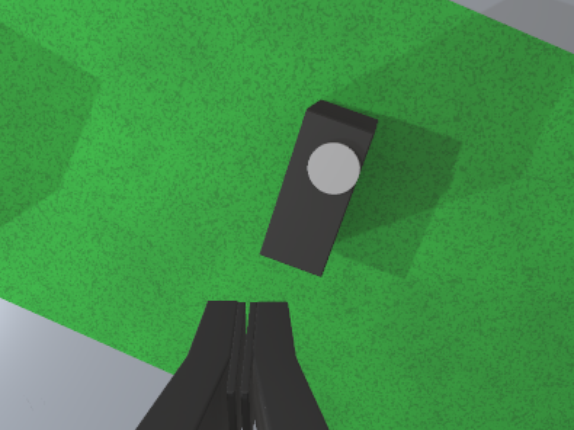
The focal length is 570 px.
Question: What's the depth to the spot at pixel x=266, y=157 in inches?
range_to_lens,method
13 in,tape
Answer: 13 in.

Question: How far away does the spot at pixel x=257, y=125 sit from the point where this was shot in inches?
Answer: 12.8 in.

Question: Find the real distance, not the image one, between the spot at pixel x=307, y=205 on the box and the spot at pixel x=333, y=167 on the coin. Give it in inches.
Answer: 0.9 in.

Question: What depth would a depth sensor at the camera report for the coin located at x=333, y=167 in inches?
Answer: 10.6 in.

